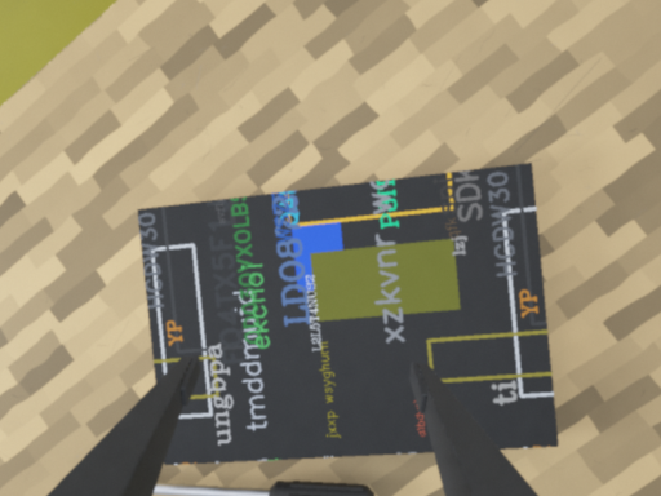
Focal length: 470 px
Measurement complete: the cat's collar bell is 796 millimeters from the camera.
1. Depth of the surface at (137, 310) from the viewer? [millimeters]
229 millimeters
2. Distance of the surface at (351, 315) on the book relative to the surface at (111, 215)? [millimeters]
130 millimeters
